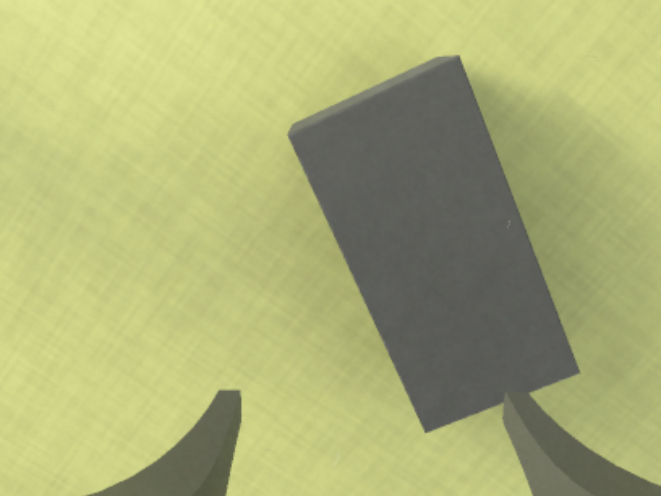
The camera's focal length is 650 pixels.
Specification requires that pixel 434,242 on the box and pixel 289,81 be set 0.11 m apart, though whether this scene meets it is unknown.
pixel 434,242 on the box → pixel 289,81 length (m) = 0.09
